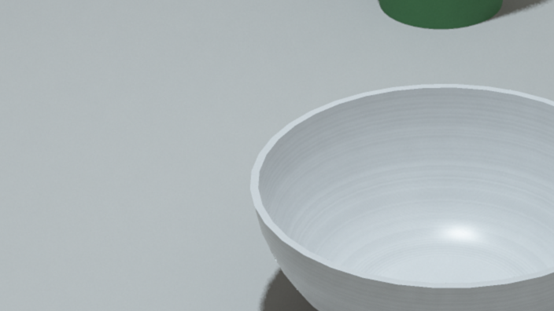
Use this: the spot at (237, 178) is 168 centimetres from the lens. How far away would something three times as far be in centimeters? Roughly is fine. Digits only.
504
